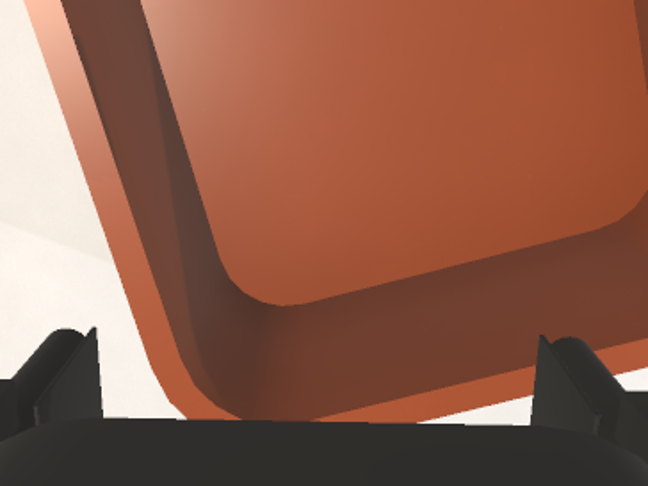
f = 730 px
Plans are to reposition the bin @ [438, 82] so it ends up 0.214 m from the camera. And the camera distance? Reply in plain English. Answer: I'd say 0.246 m.
